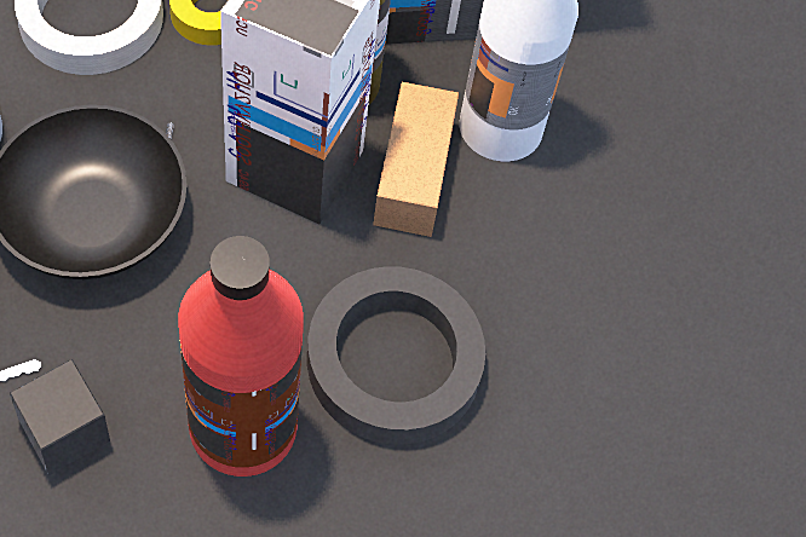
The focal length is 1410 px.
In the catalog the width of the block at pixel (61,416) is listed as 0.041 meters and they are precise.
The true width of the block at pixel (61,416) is 0.041 meters.
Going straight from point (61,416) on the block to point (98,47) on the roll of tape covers 0.265 meters.
